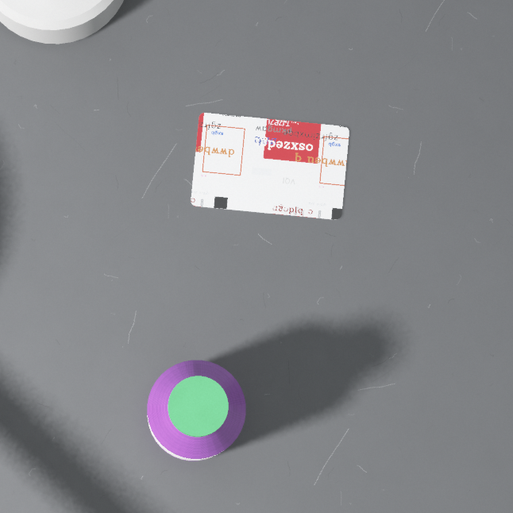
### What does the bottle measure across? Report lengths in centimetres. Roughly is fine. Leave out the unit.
5

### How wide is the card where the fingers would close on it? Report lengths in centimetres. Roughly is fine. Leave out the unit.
5

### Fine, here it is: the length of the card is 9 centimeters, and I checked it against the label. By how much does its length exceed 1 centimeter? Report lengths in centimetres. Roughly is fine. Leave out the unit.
8

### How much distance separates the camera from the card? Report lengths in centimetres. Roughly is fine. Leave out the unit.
93

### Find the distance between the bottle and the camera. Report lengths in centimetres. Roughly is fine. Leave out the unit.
81

